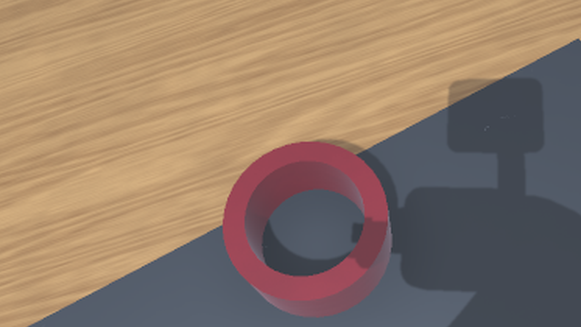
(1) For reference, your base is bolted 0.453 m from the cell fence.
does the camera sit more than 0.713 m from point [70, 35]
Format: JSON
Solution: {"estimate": false}
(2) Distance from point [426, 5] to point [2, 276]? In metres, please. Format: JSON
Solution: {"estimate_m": 0.392}
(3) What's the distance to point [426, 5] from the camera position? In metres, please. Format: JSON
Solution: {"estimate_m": 0.483}
